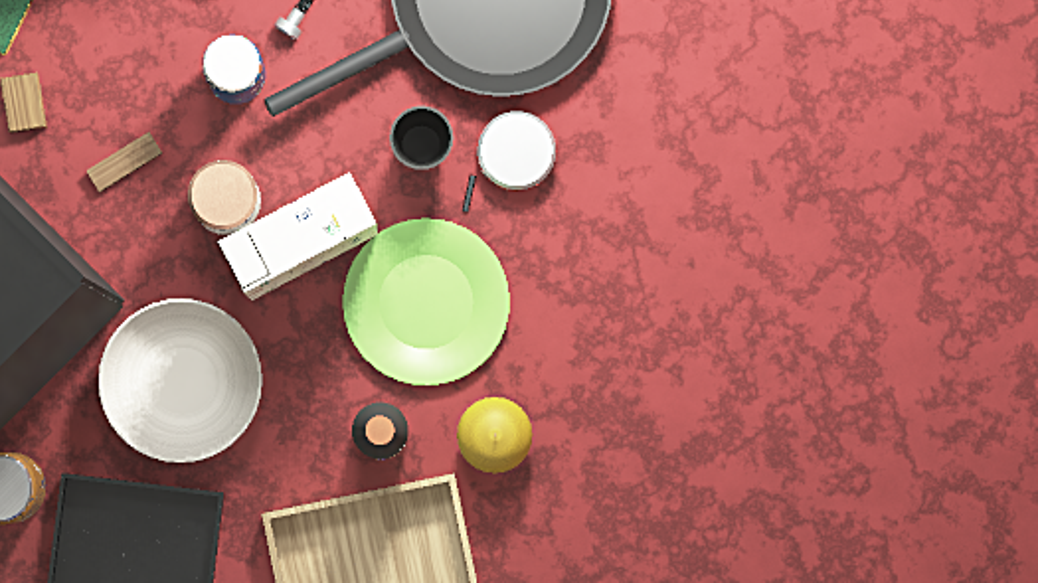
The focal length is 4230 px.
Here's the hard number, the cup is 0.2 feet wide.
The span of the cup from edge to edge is 0.2 feet.
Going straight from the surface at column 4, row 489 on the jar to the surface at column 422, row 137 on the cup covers 1.8 feet.
